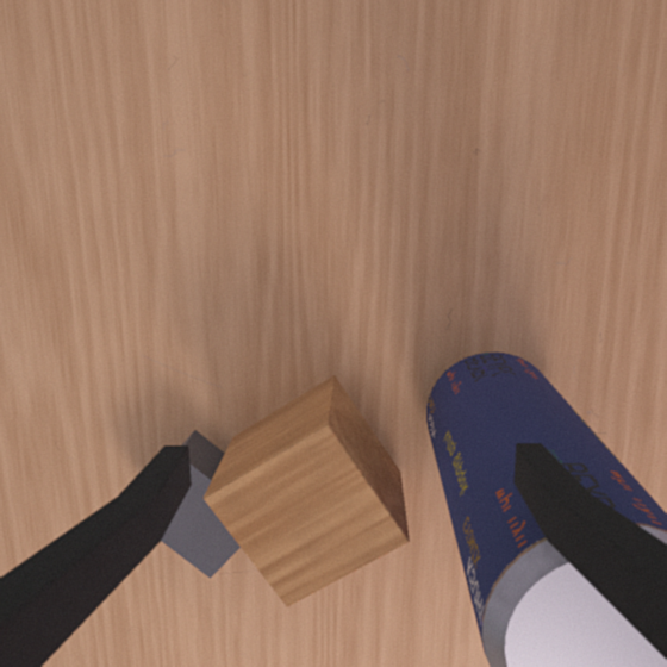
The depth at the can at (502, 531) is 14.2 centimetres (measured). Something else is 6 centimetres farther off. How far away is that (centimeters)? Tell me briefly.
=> It works out to 20.2 centimetres.
